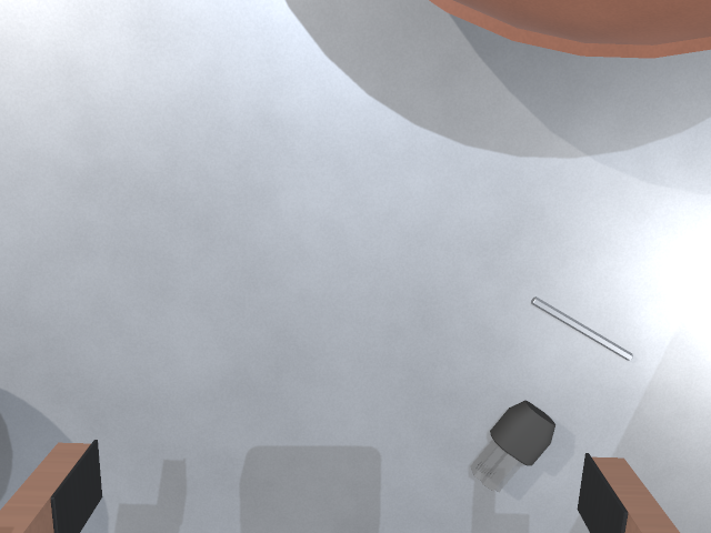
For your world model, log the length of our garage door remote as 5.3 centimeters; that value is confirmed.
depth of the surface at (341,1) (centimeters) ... 19.8
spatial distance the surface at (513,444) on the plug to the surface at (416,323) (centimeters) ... 5.4
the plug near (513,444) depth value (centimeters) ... 21.8
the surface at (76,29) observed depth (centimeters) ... 19.9
